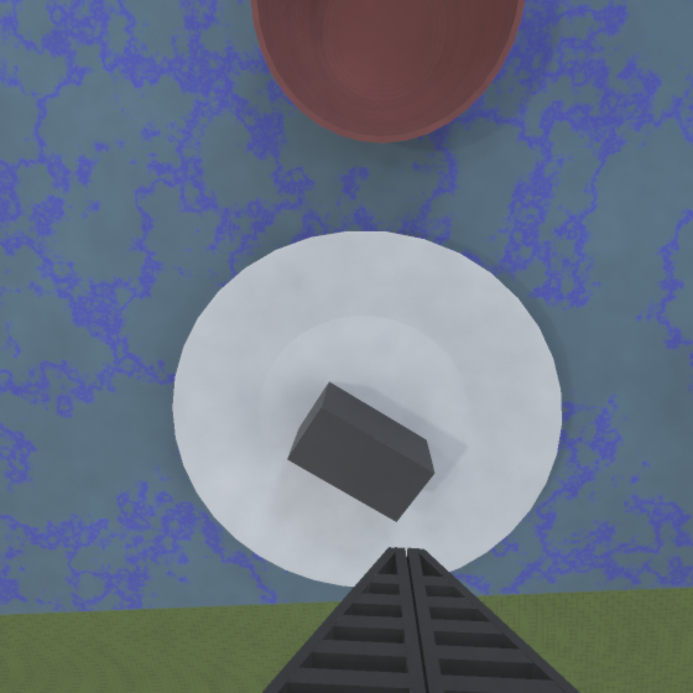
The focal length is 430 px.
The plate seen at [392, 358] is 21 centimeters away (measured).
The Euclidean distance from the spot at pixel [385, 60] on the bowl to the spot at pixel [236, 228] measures 9.4 centimeters.
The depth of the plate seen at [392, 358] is 21 centimeters.
